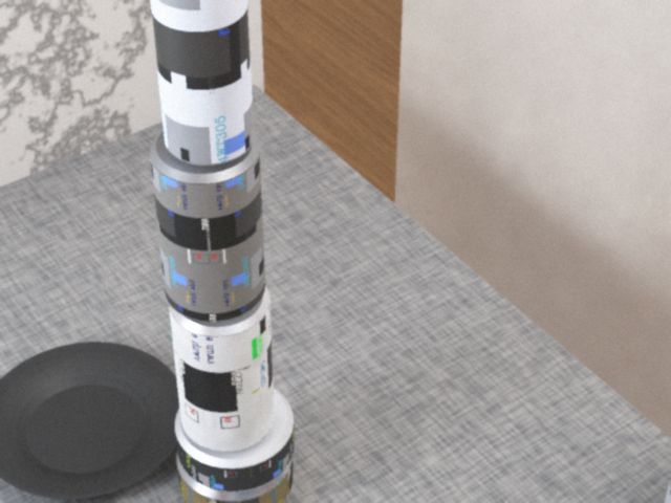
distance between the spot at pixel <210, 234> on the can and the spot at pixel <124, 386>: 30.5 cm
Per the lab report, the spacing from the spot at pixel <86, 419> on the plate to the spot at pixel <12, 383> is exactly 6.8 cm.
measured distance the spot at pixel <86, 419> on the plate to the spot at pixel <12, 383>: 6.8 cm
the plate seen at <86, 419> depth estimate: 108 cm
